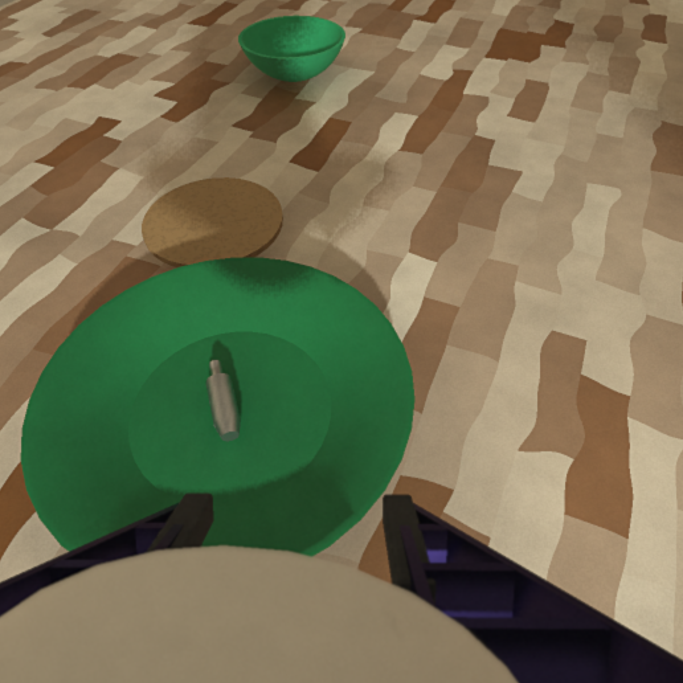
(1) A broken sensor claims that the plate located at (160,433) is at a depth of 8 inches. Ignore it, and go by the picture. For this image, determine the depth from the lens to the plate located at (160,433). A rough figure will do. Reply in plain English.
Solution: About 9 inches.
